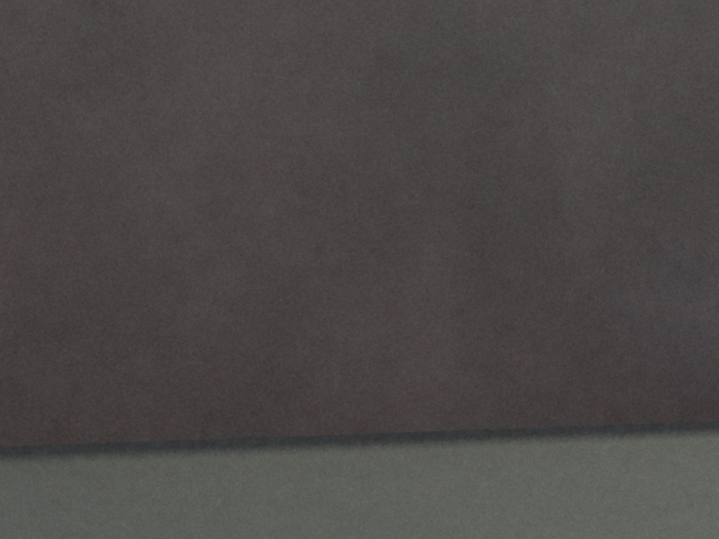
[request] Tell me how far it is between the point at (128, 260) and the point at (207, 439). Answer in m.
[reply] 0.05 m
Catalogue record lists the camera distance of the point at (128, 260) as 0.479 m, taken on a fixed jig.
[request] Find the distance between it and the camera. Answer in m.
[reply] 0.479 m
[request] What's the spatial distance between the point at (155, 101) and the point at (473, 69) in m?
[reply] 0.093 m
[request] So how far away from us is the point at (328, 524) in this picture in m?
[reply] 0.402 m
